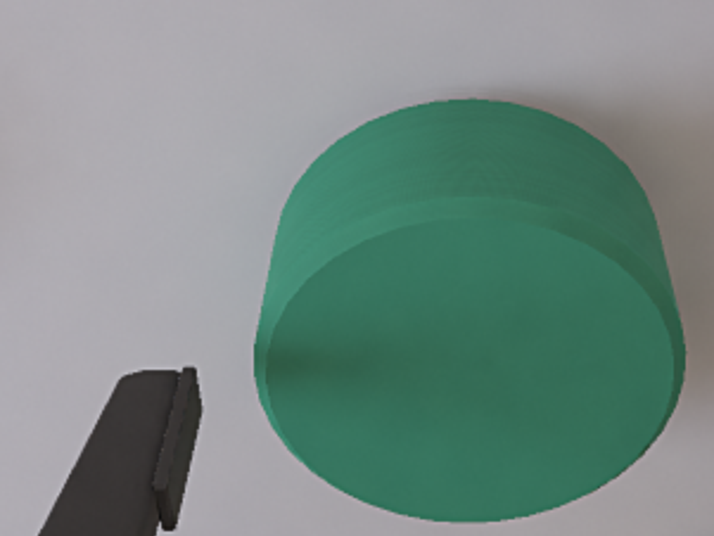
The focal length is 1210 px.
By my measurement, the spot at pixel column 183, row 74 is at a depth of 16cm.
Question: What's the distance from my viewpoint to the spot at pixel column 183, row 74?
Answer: 16cm

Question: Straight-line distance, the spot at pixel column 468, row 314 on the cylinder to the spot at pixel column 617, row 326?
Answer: 1.8cm

